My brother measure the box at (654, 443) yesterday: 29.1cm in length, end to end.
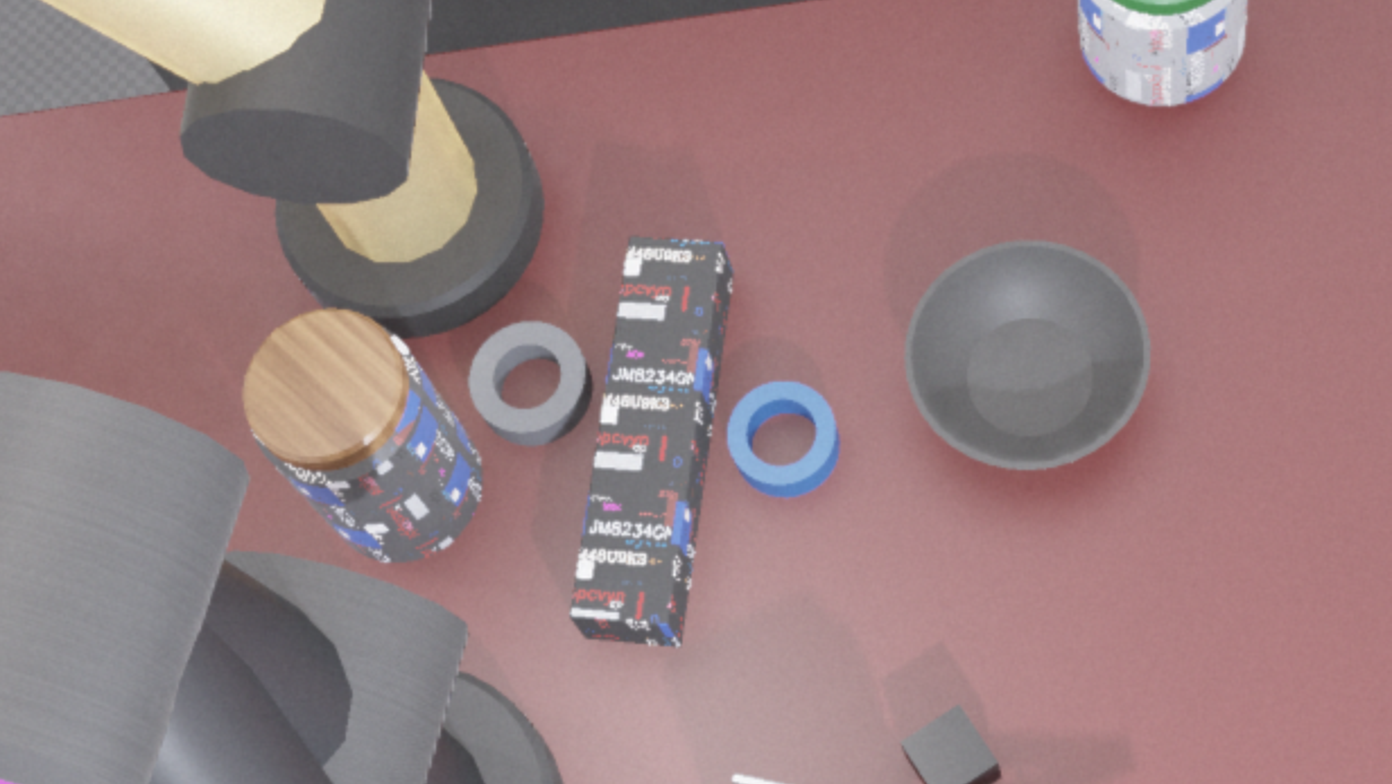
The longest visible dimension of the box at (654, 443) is 29.1cm.
